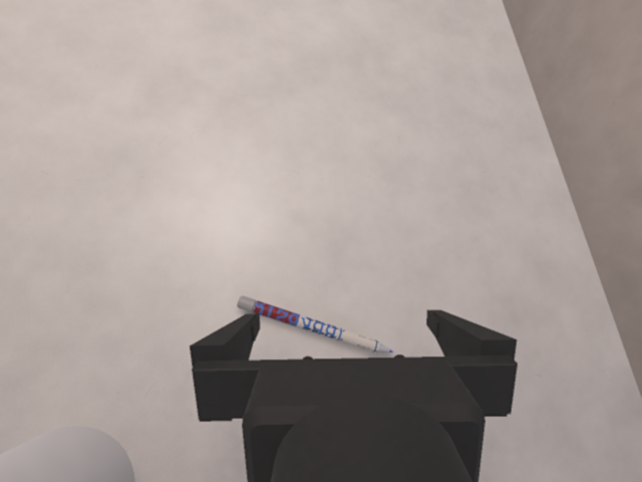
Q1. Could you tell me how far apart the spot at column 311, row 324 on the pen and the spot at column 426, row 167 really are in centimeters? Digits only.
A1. 19.2

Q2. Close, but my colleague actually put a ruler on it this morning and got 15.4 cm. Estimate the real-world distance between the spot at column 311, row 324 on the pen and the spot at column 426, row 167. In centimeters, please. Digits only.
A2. 15.4

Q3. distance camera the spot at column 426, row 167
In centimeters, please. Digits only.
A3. 23.3

